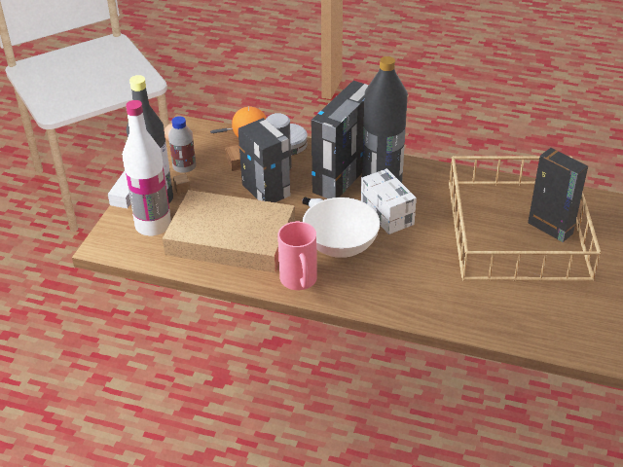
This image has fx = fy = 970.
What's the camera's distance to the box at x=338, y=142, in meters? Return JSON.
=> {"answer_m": 1.99}
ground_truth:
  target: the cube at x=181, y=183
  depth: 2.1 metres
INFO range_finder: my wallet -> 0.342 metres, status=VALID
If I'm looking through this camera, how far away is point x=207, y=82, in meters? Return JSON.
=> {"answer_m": 4.05}
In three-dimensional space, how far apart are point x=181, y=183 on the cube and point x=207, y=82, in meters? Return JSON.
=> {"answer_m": 2.03}
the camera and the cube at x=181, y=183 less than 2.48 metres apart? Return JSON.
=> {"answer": true}
